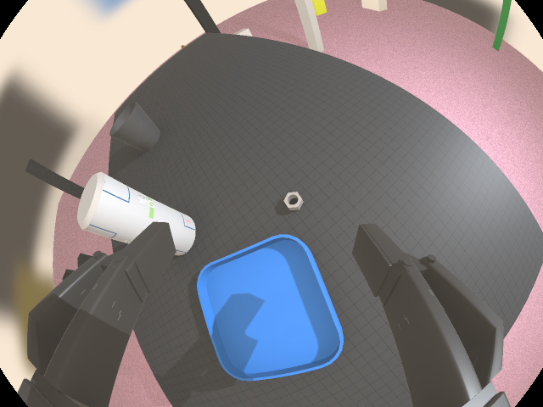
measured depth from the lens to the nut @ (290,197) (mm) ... 199
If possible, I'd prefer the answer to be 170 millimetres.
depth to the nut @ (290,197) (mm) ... 199
